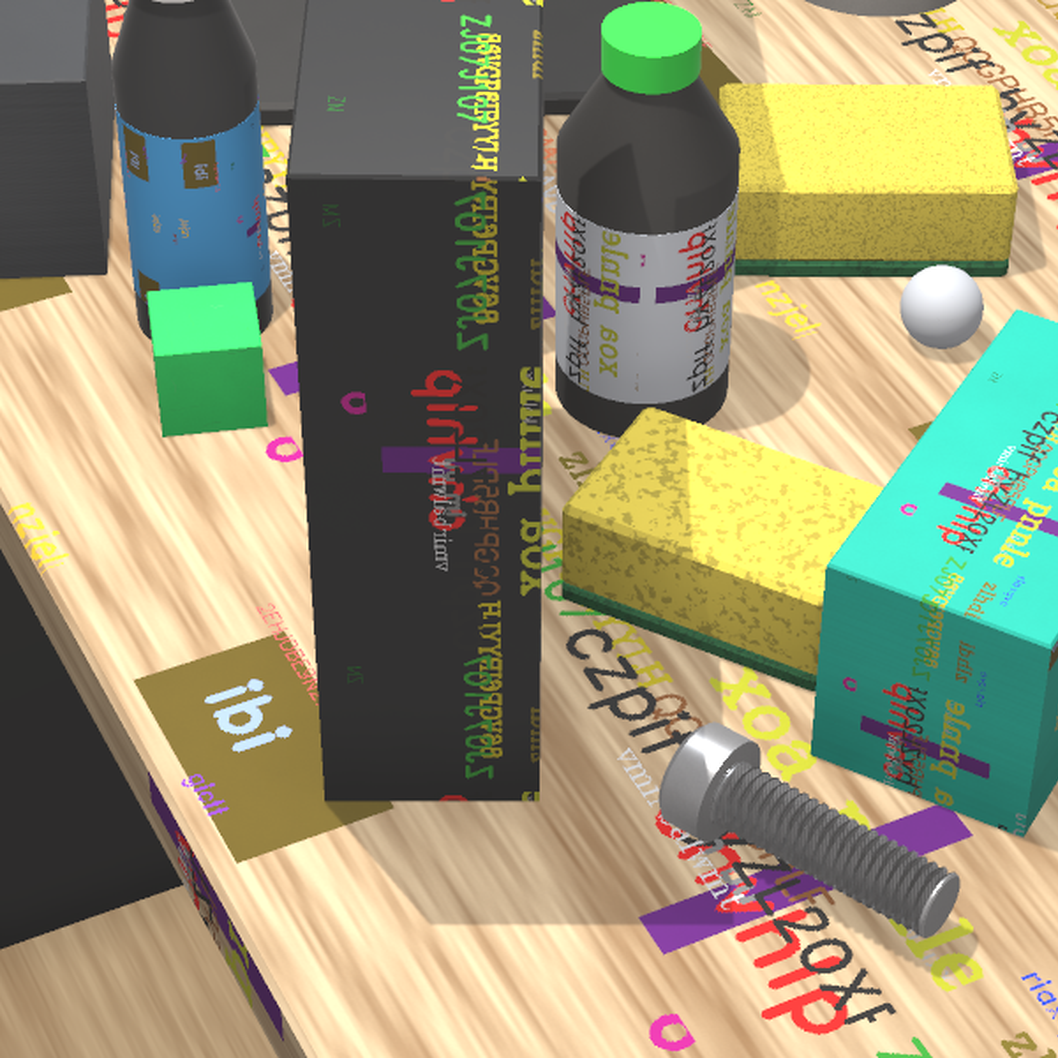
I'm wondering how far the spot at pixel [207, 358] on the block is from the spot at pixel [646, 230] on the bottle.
145 millimeters
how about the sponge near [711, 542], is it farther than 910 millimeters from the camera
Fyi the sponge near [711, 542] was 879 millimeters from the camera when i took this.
No
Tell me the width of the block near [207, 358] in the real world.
32 millimeters
